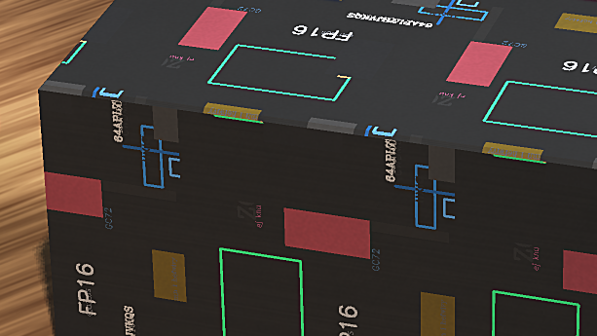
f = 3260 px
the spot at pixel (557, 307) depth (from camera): 0.59 metres
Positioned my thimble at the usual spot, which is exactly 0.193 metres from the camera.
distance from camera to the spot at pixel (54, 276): 0.624 metres
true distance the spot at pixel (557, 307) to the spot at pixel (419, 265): 0.026 metres
